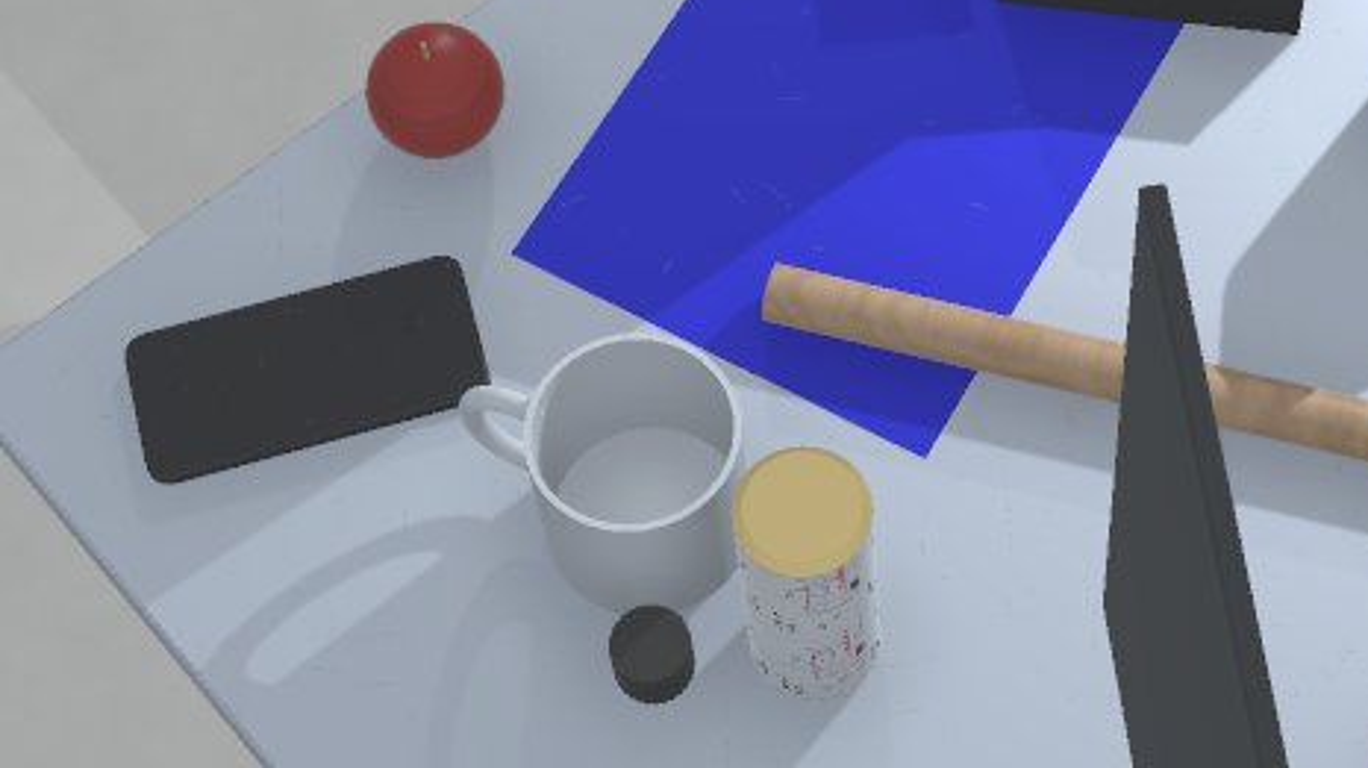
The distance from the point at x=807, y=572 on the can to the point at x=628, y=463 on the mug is 0.18 m.
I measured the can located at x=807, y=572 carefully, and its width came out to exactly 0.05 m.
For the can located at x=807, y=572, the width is 0.05 m.
